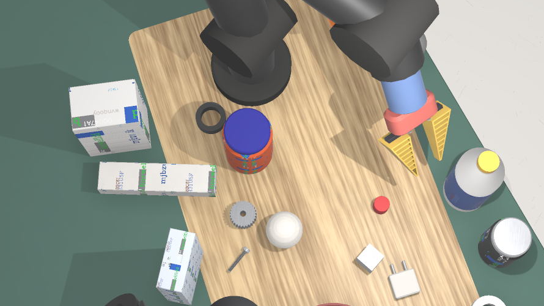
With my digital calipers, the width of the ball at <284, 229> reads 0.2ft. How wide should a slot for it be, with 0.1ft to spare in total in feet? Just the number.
0.3

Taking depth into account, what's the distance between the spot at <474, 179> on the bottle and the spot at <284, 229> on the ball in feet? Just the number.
1.1

